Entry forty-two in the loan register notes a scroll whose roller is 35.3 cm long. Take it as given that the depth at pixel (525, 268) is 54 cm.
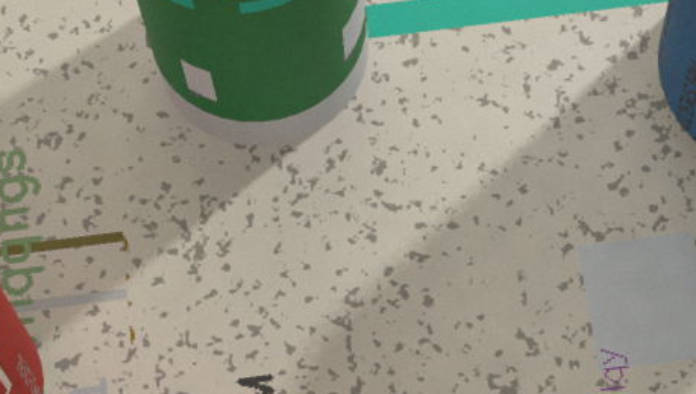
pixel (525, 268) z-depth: 54 cm
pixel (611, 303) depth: 53.5 cm
